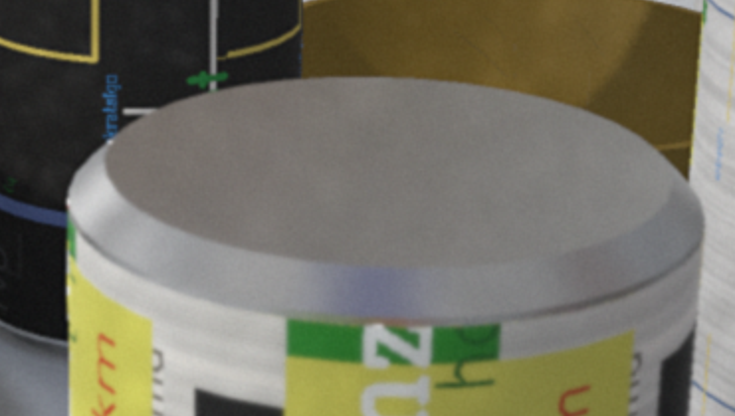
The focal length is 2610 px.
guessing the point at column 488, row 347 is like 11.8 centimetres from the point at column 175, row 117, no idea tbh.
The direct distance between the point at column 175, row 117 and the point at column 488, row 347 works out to 6.2 centimetres.
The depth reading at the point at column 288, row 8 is 51 centimetres.
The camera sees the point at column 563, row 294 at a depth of 27.7 centimetres.
